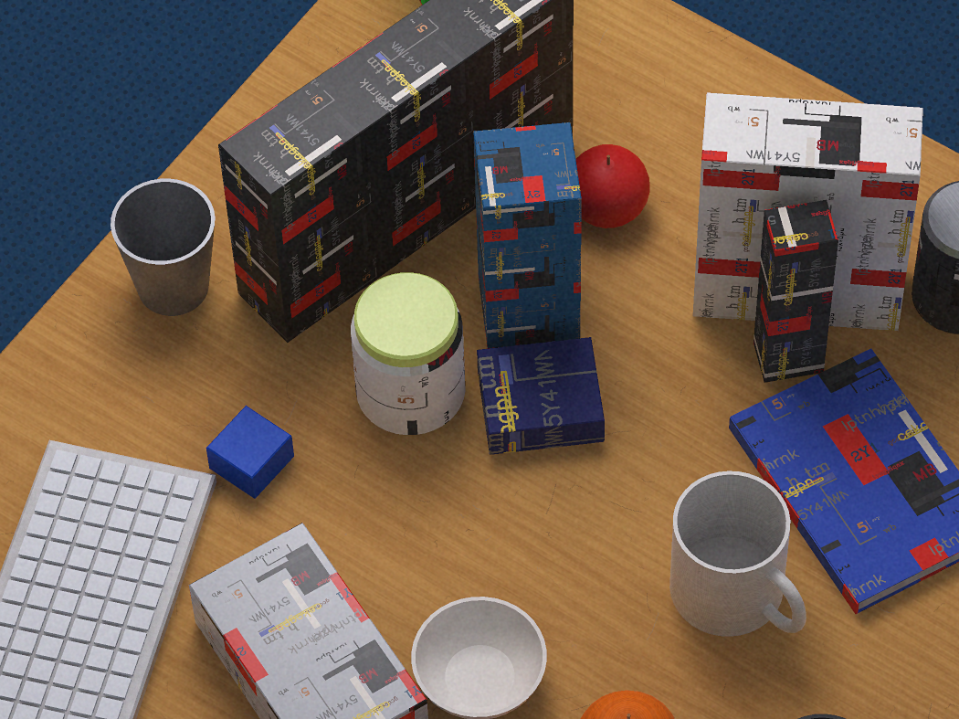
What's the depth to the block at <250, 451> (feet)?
9 ft
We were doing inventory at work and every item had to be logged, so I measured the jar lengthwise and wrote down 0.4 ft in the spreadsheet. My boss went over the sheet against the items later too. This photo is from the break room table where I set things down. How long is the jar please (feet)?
0.4 ft
